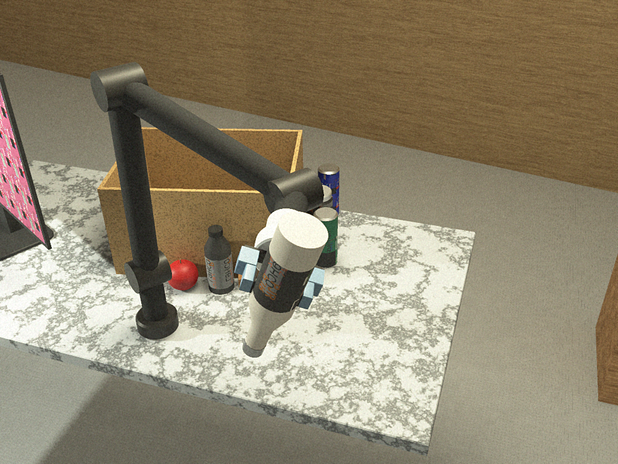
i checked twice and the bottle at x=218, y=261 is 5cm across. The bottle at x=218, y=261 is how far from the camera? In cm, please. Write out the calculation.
Actual size = 5.0 cm (as stated)
Endpoints: (205, 261), (231, 258)
Size in the image = sqrt((231 - 205)^2 + (261 - 258)^2) = 26 px
Focal length: about 660 px
Depth = focal length * actual size / size in the image = 660 * 5.0 / 26 = 126.9 cm
